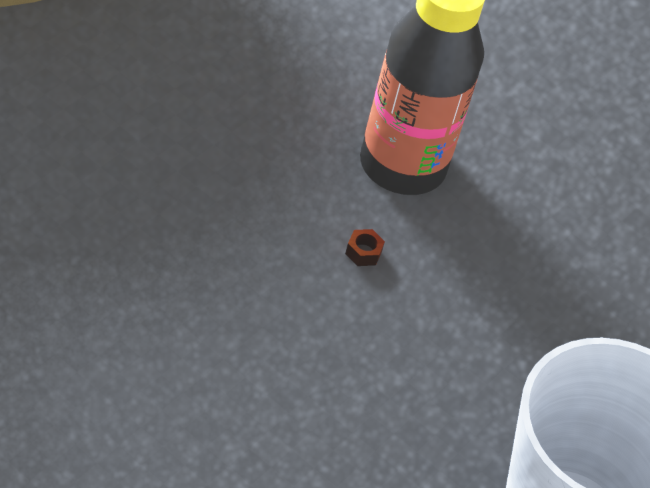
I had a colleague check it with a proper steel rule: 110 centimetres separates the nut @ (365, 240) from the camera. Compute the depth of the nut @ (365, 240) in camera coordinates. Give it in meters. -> 1.1 m
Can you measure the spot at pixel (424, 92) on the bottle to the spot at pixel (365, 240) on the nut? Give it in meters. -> Approx. 0.104 m
